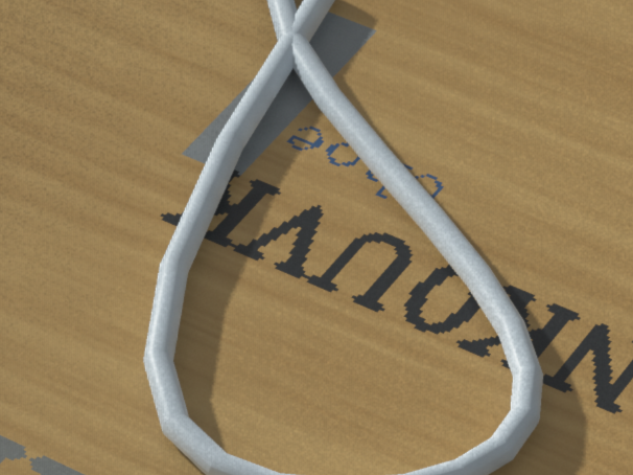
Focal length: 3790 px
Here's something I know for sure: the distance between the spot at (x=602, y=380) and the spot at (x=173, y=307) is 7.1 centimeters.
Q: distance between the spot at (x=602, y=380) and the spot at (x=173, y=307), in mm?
Using the given value, 71 mm.
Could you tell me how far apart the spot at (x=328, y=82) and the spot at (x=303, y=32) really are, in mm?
It comes to 14 mm.
